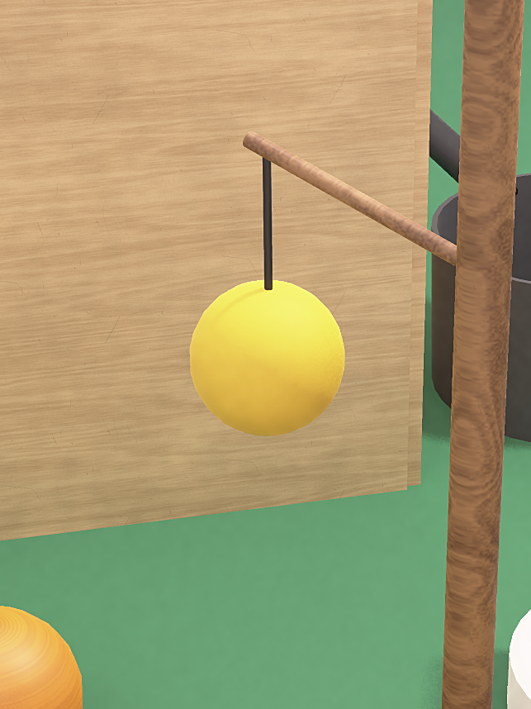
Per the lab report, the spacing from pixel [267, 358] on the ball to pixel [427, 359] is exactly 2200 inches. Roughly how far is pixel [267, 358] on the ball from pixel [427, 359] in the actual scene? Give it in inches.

I think there's been a mix-up: it looks like 19.3 inches, not 2200 inches.

